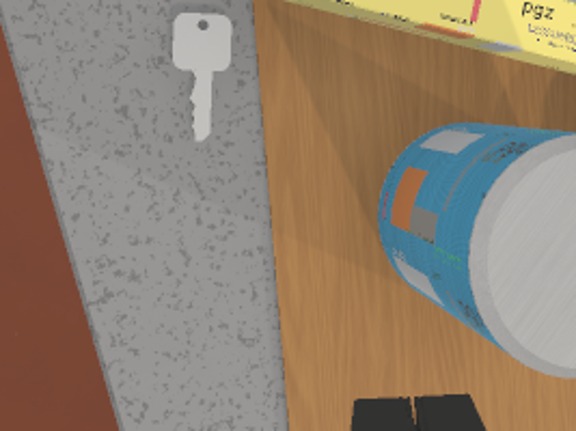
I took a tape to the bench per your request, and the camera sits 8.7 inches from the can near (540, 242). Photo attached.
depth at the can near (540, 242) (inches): 8.7
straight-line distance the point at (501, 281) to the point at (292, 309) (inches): 3.9
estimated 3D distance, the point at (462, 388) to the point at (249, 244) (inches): 3.5
